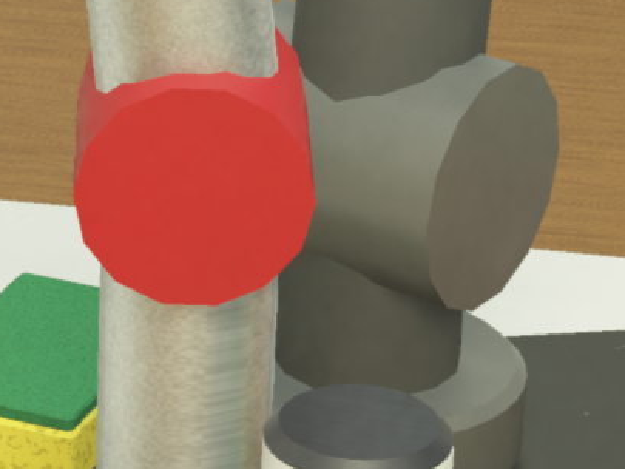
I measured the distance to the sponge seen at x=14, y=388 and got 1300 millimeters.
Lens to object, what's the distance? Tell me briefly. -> The z-distance from the camera to the sponge seen at x=14, y=388 is 1300 millimeters.
